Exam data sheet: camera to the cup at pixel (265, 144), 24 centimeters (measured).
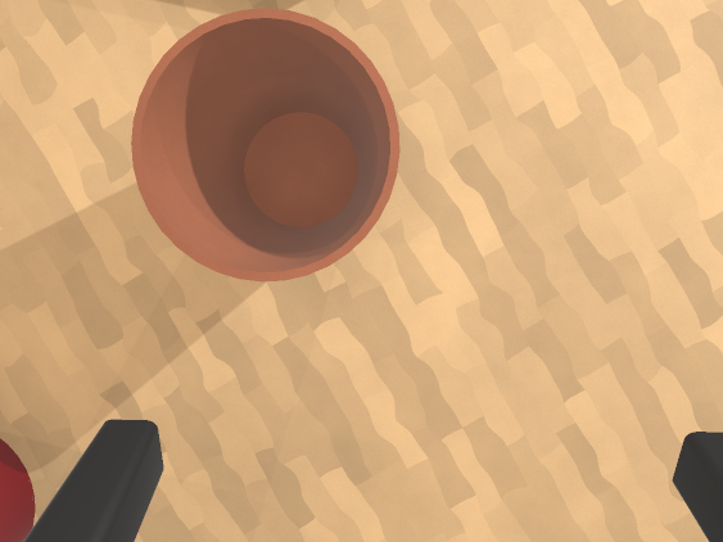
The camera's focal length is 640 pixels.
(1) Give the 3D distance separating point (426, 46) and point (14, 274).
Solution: 18.3 centimeters
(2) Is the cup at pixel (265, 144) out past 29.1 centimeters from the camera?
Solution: No
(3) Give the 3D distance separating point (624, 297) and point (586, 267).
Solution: 1.9 centimeters
